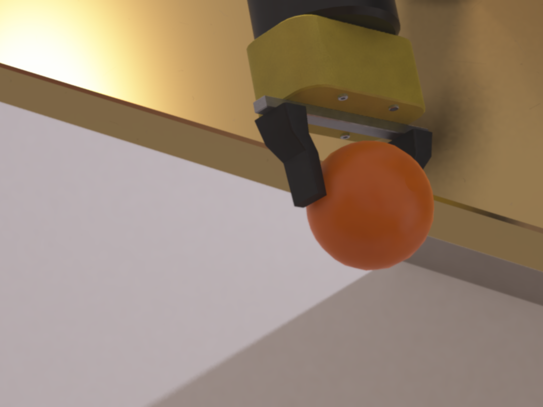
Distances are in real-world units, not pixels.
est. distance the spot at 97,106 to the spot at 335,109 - 25.7 centimetres
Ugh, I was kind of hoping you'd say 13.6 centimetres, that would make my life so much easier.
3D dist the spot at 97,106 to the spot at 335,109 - 25.7 centimetres
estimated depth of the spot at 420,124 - 111.1 centimetres
